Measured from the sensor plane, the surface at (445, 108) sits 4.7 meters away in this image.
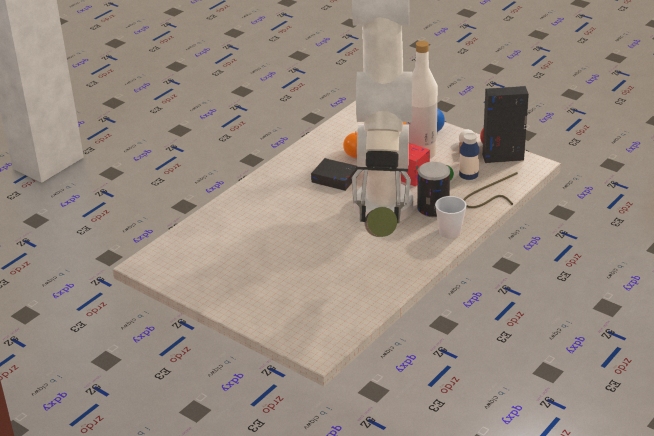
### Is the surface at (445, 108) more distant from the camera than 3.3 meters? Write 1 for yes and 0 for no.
1

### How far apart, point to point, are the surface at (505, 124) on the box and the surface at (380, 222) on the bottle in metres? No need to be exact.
0.6 meters

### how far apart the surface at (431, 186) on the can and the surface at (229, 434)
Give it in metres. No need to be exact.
1 meter

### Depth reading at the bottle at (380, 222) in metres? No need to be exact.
2.5 meters

